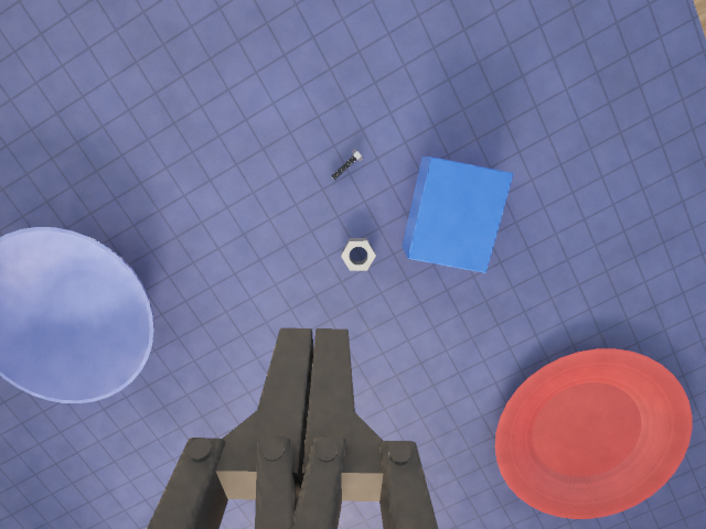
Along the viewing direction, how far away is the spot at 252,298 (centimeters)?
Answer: The spot at 252,298 sits about 39 centimetres away.
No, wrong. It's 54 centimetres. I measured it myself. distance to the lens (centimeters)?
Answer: That's 54 centimetres.
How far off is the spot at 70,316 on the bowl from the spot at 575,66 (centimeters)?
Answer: It comes to 66 centimetres.
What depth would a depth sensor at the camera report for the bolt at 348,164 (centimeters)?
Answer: It's 49 centimetres away.
